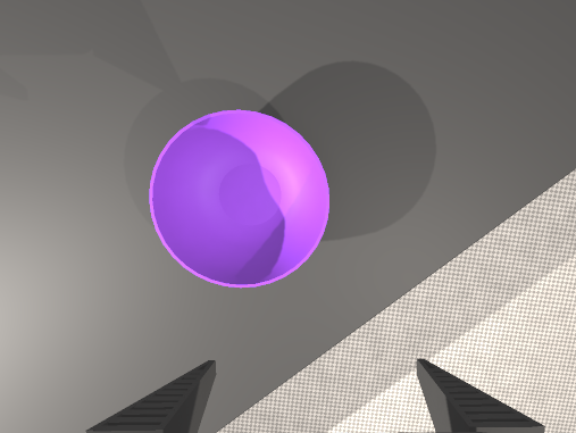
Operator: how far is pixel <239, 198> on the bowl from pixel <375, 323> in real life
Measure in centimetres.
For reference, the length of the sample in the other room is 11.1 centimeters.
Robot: 108.3 centimeters
